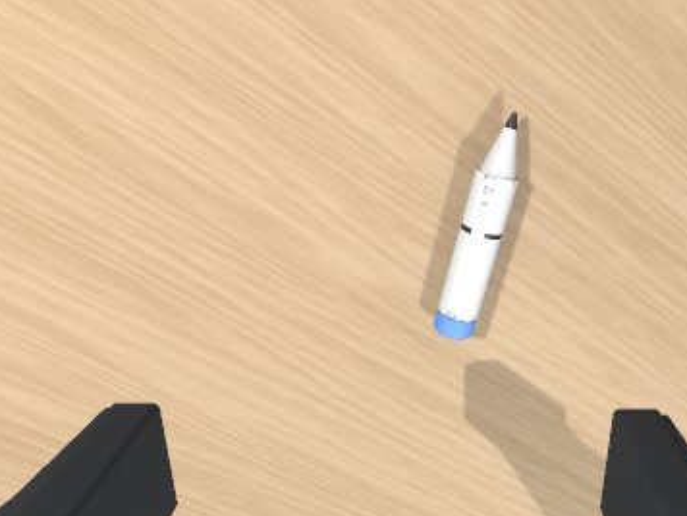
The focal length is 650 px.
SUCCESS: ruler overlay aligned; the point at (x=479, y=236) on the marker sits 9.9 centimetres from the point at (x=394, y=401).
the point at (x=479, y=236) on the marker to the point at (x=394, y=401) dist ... 9.9 centimetres
